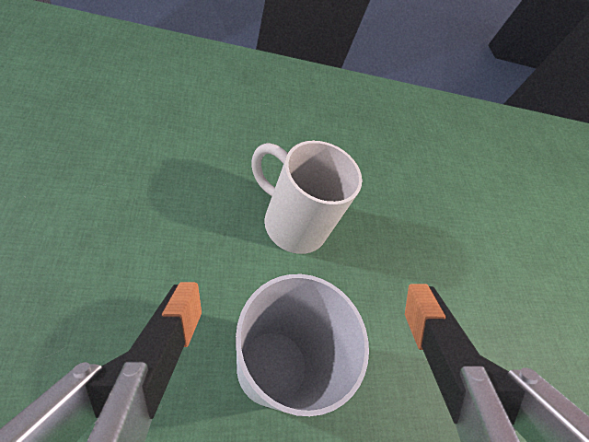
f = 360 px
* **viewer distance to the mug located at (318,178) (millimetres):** 377
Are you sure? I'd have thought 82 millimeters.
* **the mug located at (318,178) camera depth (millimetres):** 377
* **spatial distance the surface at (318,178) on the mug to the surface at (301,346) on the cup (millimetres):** 168
